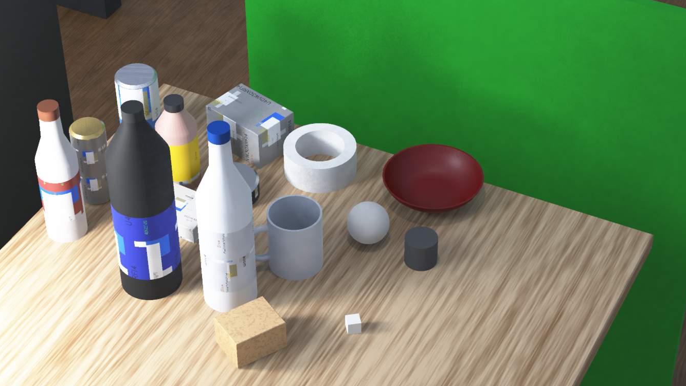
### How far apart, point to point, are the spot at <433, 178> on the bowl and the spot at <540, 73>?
0.33m

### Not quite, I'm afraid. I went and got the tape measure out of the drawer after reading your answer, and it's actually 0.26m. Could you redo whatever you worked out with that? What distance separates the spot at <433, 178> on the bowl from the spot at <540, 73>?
0.26m

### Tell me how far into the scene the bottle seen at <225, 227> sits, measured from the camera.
1.69m

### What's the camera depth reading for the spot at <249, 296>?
1.77m

